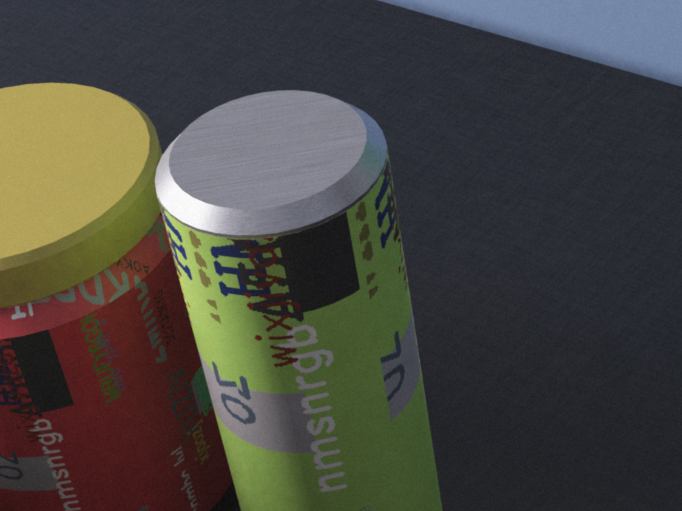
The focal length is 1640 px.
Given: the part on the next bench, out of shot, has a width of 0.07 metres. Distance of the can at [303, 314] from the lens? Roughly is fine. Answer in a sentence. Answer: The camera is separated from the can at [303, 314] by 0.36 metres.
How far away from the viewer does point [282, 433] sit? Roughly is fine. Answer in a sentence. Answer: Relative to the camera, point [282, 433] sits at a depth of 0.39 metres.
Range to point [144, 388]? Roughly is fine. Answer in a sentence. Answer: Relative to the camera, point [144, 388] sits at a depth of 0.42 metres.
